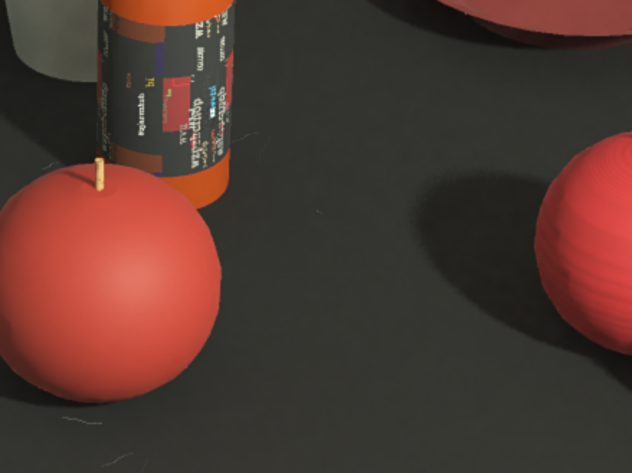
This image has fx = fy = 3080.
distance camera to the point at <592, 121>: 112 centimeters.
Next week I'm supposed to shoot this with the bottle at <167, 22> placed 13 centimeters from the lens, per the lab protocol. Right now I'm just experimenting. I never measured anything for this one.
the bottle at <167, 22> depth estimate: 102 centimeters.
